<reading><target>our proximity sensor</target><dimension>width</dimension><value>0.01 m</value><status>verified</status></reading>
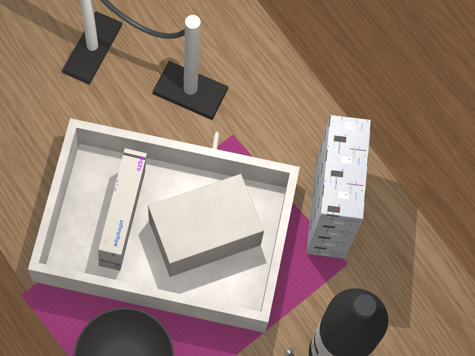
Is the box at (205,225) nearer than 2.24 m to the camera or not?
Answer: yes
